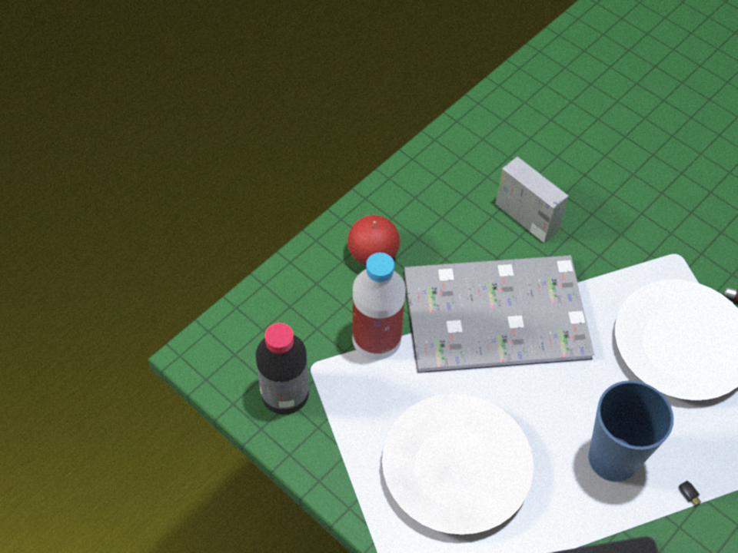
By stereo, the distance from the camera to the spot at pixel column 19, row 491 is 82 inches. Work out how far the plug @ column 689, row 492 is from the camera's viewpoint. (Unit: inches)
The camera is 47.4 inches from the plug @ column 689, row 492.
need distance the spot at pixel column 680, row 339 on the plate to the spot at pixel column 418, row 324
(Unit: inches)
Straight line: 12.5 inches.
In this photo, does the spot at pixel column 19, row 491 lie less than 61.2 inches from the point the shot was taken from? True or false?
false
